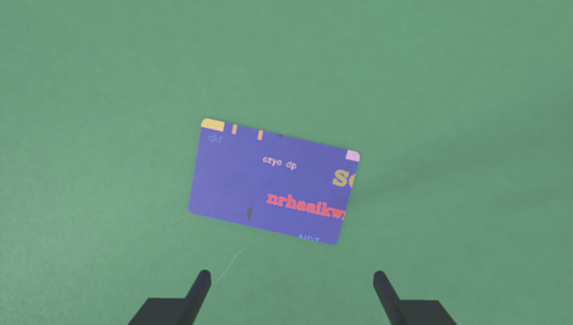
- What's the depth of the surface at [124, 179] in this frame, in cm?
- Around 16.8 centimeters.
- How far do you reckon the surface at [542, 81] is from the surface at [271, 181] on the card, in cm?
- Around 14.5 centimeters.
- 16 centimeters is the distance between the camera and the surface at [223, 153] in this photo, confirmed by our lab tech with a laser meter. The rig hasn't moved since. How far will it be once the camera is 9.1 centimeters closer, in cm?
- 6.9 centimeters.
